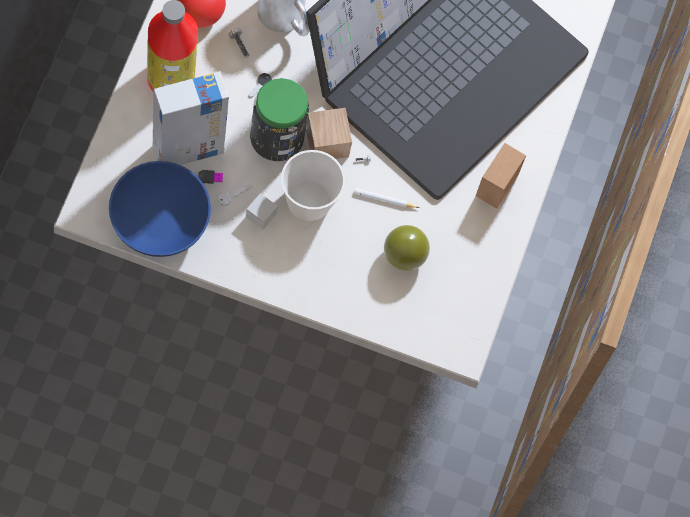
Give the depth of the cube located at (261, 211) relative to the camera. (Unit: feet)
about 10.9 feet
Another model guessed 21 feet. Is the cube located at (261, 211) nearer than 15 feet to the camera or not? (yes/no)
yes
